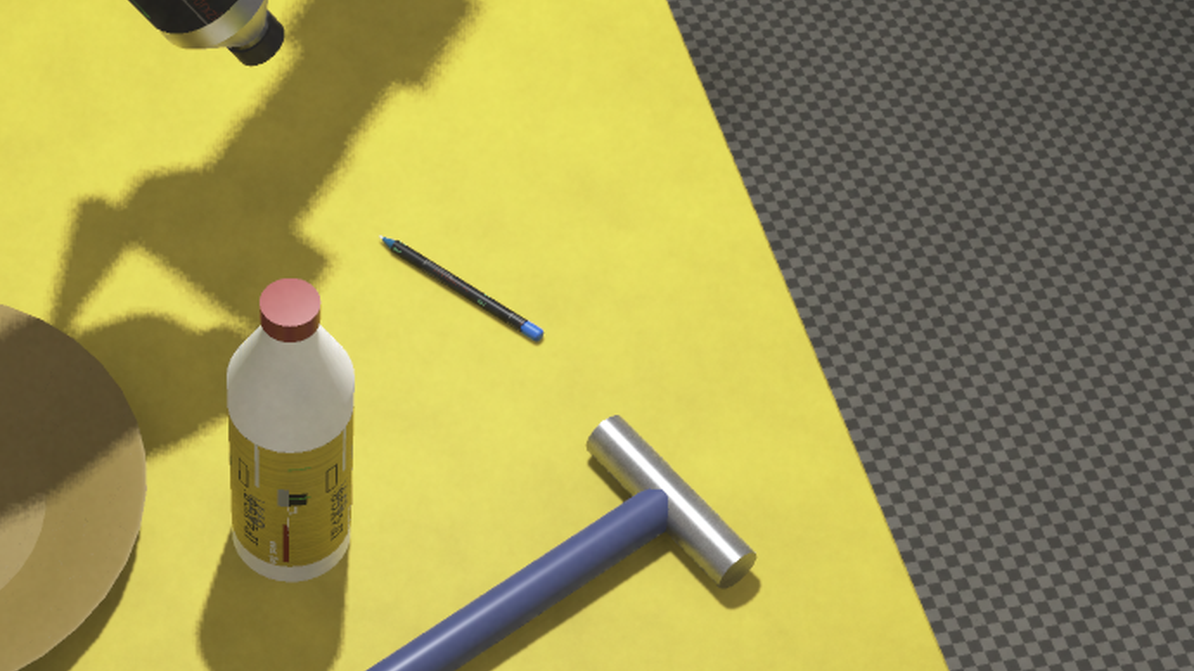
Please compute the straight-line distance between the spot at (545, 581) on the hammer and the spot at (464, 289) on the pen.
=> 0.21 m.
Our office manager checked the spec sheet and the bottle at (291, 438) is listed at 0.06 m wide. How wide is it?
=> 0.06 m.
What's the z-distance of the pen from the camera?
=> 1.45 m.
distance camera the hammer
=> 1.3 m.
